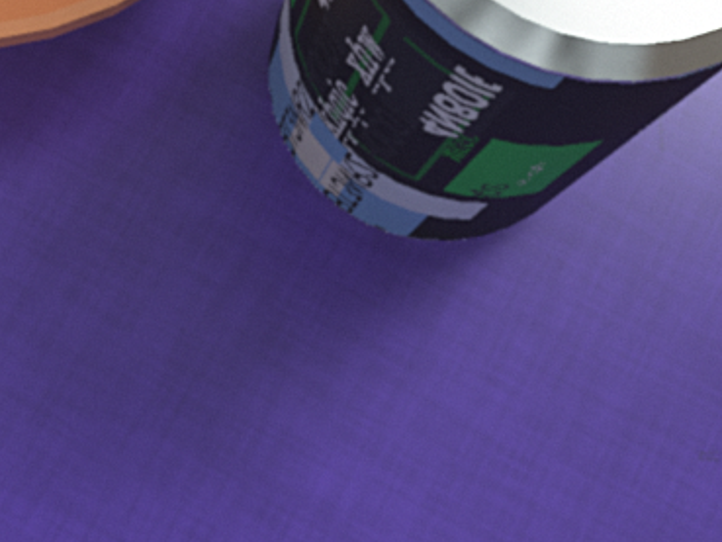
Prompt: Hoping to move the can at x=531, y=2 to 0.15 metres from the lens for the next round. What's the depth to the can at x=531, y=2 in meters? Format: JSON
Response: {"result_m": 0.186}

